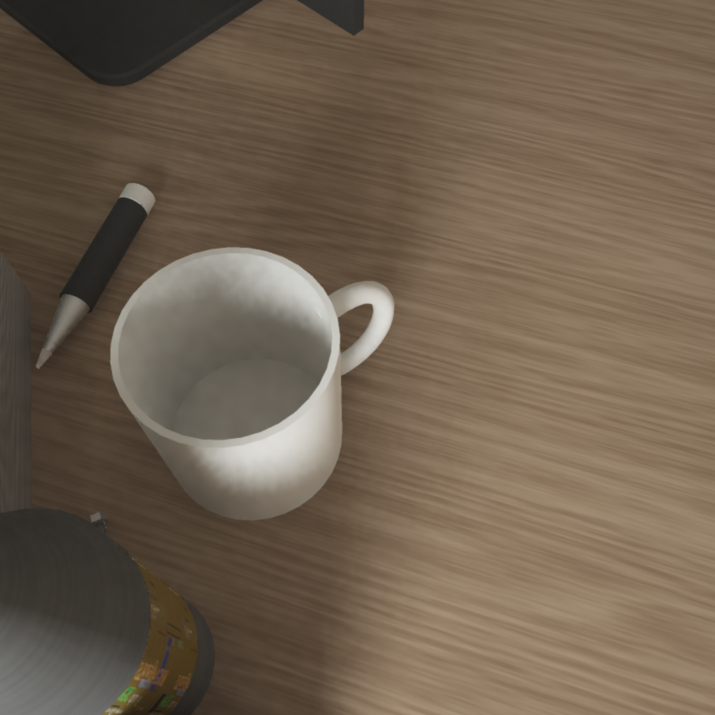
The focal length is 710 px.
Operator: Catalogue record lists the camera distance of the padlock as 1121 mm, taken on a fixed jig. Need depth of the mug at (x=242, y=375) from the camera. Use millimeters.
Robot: 374 mm
